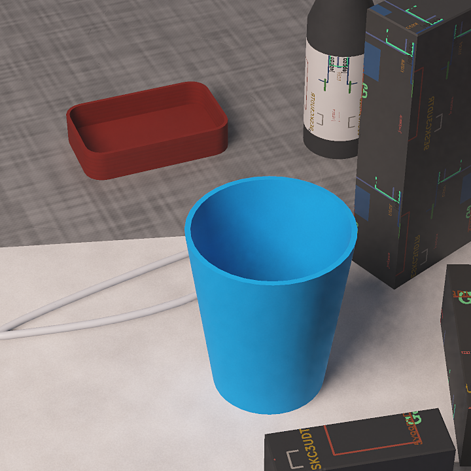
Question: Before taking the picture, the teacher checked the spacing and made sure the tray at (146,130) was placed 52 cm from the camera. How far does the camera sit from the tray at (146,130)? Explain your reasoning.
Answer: Depth: about 52.0 cm (as stated)
There's nothing to calculate: the depth is 52.0 cm.
